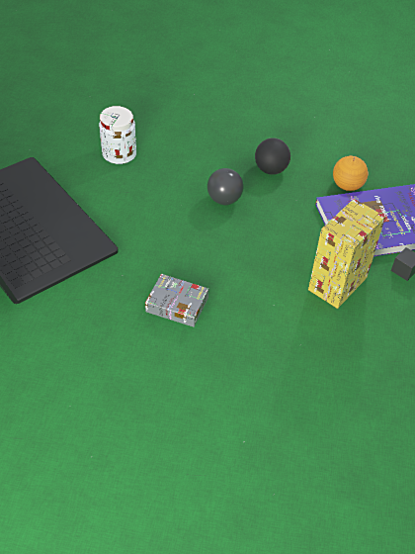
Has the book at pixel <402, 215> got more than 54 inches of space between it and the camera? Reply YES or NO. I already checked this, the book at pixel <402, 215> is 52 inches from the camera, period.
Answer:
NO
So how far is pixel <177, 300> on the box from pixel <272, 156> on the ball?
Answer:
14 inches
